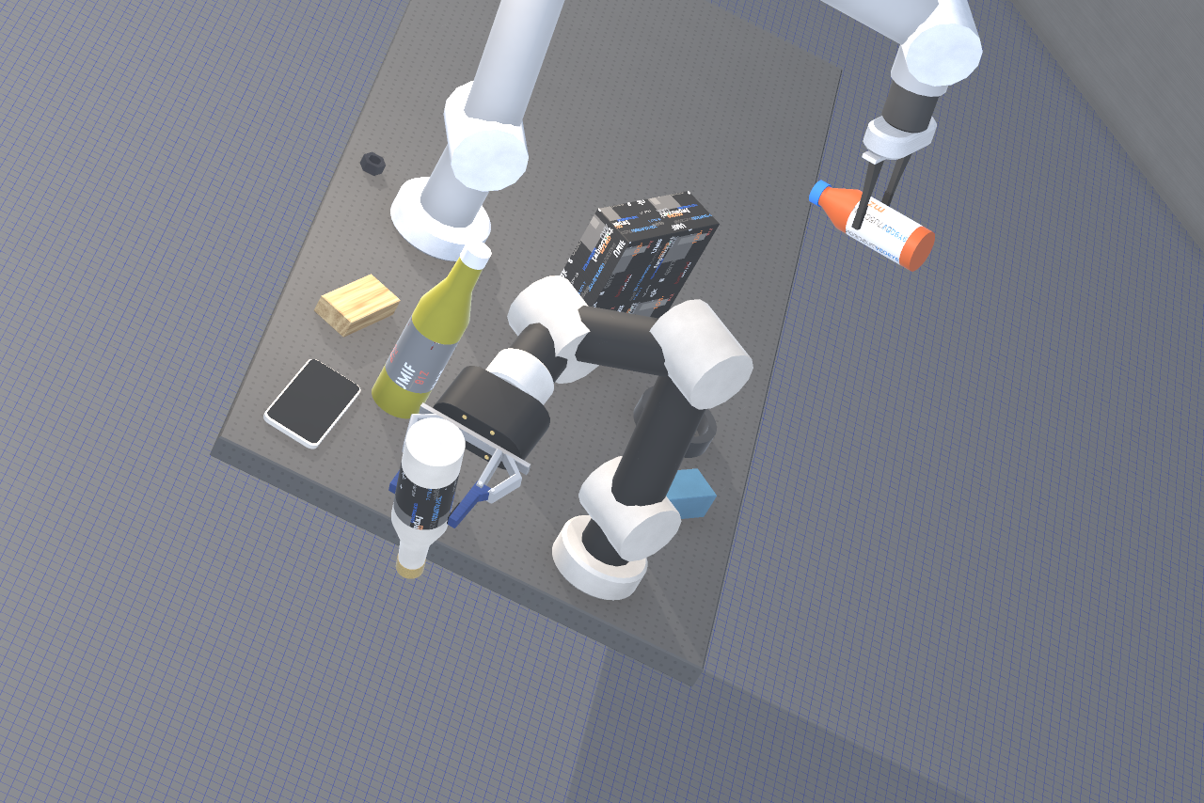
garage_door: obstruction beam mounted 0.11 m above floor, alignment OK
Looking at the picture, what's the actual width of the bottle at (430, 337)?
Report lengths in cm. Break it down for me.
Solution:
Depth ≈ 423.6 cm
Edge pixels: (411, 315), (458, 340)
Size in the image = √((458 − 411)² + (340 − 315)²) = 53 px
Focal length ≈ 3840 px
True size = depth × size in the image ÷ focal length = 423.6 × 53 ÷ 3840 = 5.8 cm
